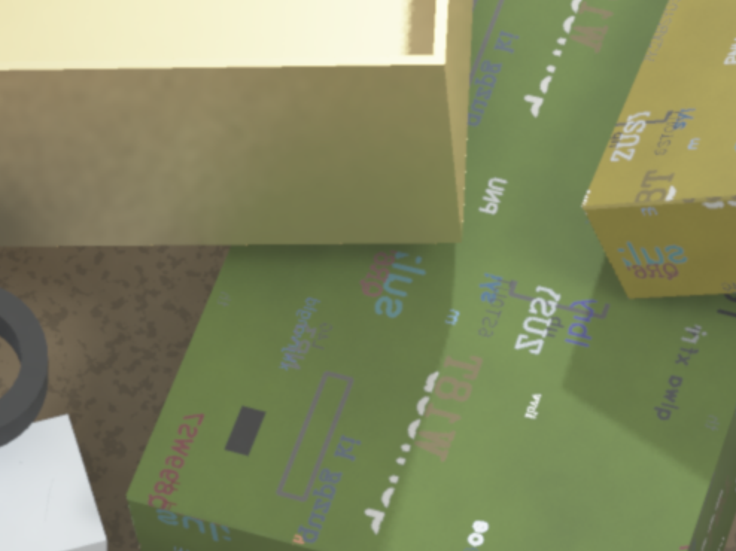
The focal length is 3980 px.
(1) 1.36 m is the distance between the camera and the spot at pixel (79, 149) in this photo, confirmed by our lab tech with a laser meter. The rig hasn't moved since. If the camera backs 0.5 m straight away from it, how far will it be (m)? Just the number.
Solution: 1.86
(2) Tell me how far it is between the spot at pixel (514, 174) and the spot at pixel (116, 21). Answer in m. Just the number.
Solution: 0.16
